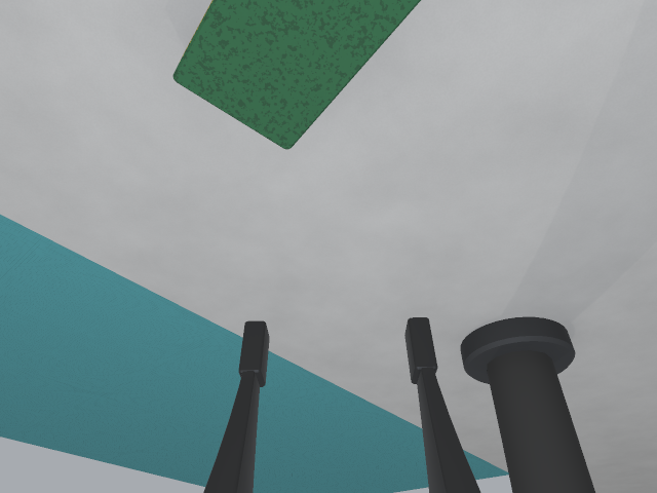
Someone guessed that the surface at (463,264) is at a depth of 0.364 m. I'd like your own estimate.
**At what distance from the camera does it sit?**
0.306 m

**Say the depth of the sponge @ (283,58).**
0.173 m

